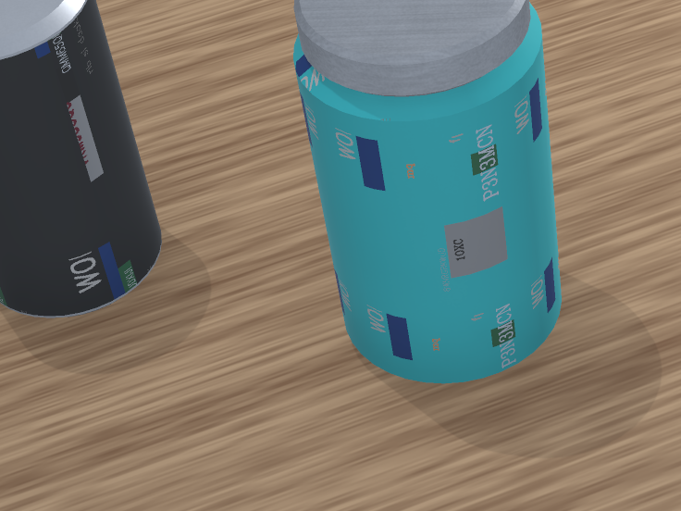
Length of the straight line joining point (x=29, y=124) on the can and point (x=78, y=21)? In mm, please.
37 mm
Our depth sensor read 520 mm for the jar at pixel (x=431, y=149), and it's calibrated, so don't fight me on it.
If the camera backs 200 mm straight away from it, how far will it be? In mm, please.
720 mm
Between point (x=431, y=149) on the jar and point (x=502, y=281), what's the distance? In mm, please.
63 mm
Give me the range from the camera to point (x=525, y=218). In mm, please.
554 mm
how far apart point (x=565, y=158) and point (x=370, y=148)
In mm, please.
164 mm
